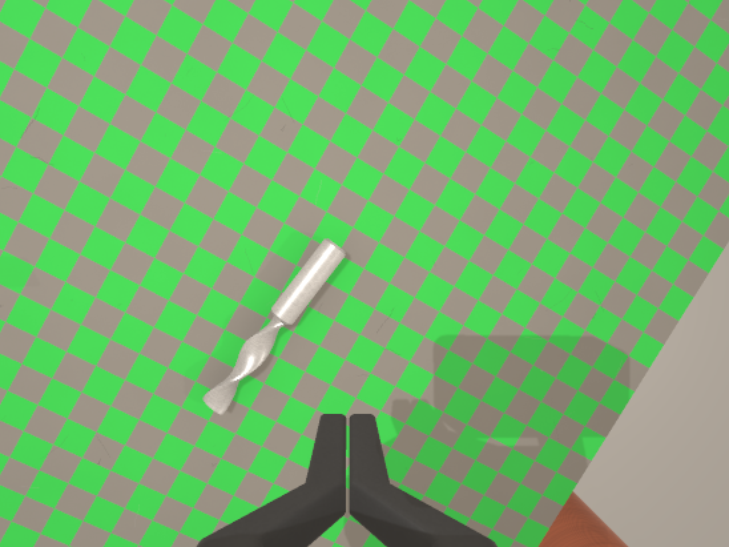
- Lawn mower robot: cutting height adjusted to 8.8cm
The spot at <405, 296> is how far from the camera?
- About 19.7cm.
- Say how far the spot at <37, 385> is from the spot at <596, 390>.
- It's about 27.8cm.
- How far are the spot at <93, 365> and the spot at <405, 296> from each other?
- The distance is about 15.1cm.
